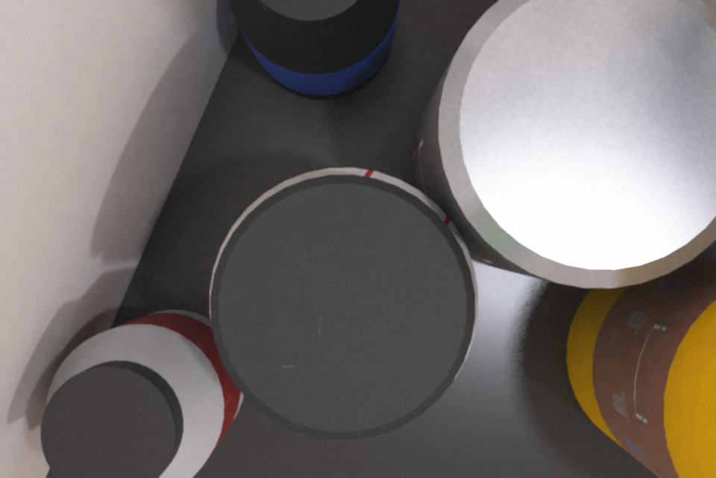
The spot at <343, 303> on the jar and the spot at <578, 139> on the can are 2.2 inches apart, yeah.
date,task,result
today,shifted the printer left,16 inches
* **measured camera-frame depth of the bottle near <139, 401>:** 9.9 inches
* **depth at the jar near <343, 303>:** 9.3 inches
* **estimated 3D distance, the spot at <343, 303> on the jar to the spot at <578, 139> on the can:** 2.2 inches
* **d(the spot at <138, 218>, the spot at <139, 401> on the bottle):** 2.9 inches
